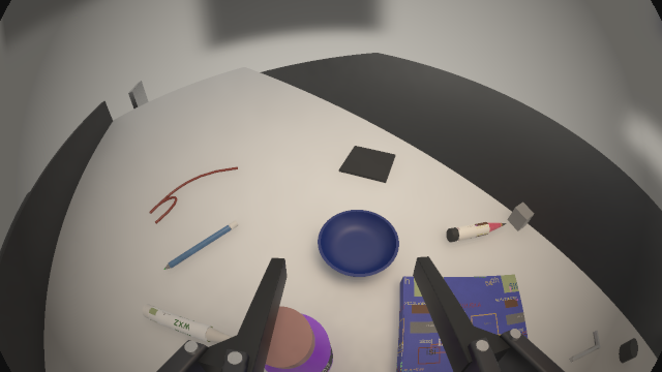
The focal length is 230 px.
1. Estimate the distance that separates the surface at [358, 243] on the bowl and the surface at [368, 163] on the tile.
14.3 centimetres
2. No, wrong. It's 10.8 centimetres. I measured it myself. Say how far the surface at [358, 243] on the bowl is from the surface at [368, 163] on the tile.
10.8 centimetres
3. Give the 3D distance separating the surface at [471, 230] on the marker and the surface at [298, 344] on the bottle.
17.2 centimetres
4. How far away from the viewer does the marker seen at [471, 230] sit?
17.1 centimetres
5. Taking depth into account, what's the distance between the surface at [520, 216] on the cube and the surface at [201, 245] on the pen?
30.3 centimetres
